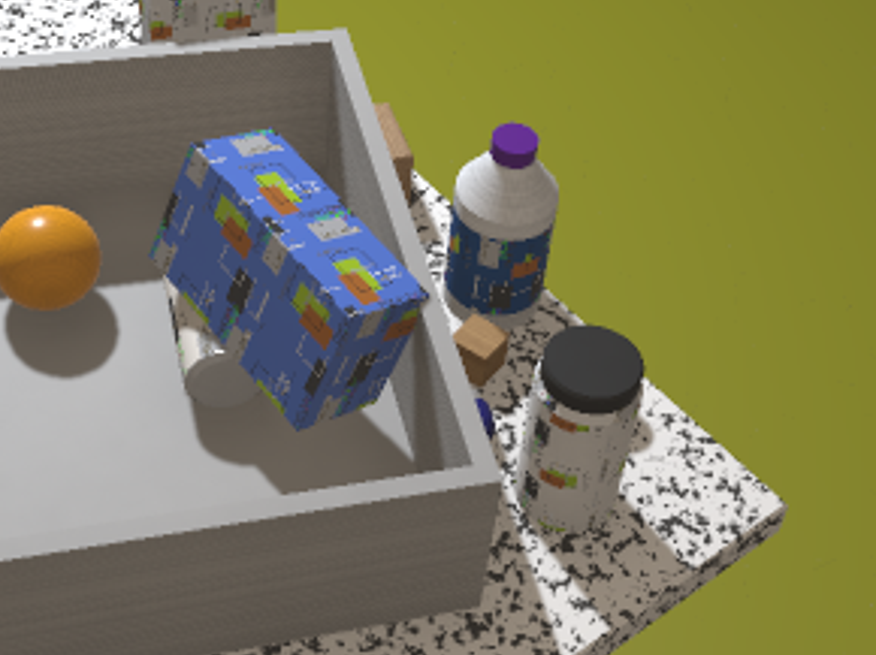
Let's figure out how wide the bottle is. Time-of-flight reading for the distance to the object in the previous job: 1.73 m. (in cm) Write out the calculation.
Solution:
Distance from the camera: about 109.1 cm
Edges: (451, 216), (552, 233)
Apparent size = sqrt((552 - 451)^2 + (233 - 216)^2) = 102 px
Focal length: about 1680 px
Actual size = distance from the camera * apparent size / focal length = 109.1 * 102 / 1680 = 6.6 cm
